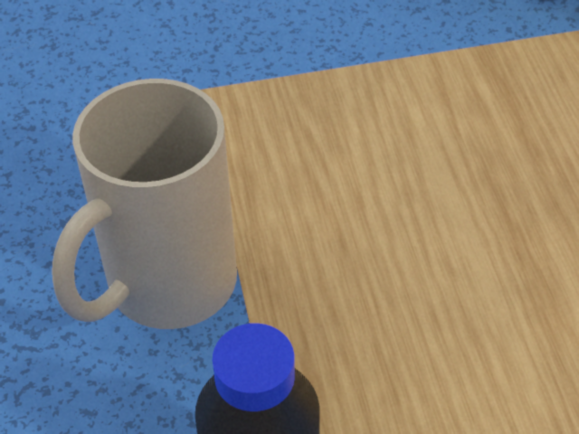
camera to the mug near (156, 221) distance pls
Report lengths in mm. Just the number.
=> 489
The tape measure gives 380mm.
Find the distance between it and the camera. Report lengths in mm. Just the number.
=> 380
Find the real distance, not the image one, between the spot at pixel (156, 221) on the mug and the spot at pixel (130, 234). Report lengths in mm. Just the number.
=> 13
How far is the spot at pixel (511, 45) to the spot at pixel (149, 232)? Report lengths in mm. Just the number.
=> 240
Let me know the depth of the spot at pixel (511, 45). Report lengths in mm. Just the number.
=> 537
